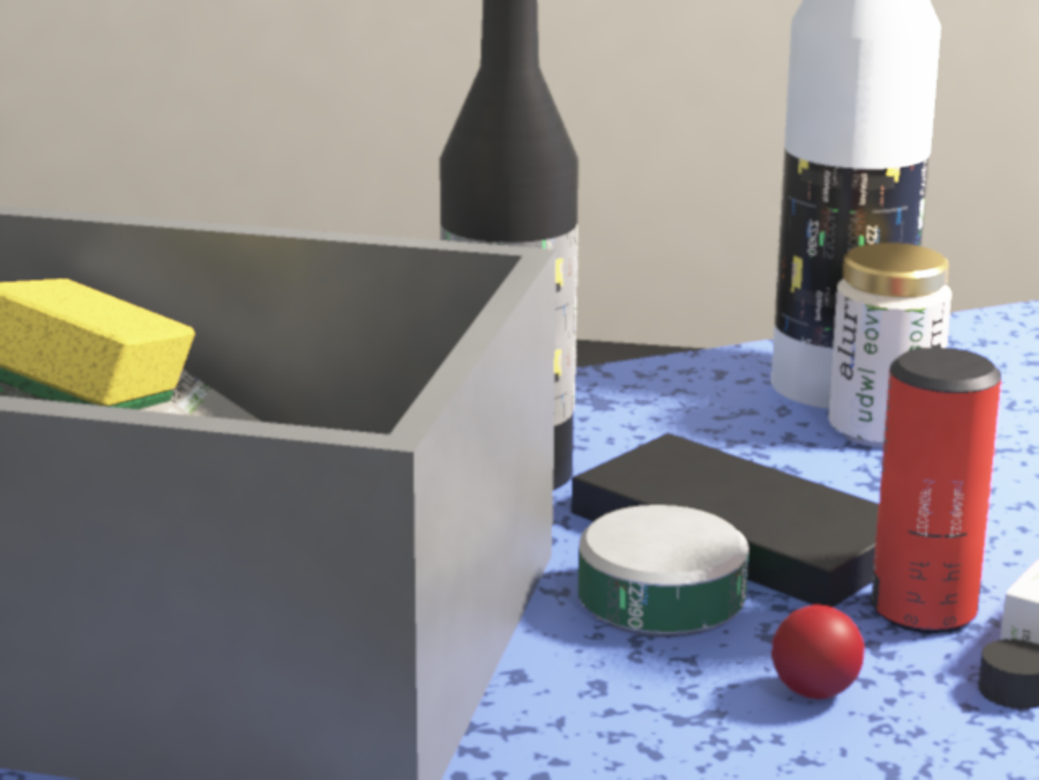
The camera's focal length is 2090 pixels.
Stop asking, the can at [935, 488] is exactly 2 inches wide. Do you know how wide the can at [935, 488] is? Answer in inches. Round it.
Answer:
2
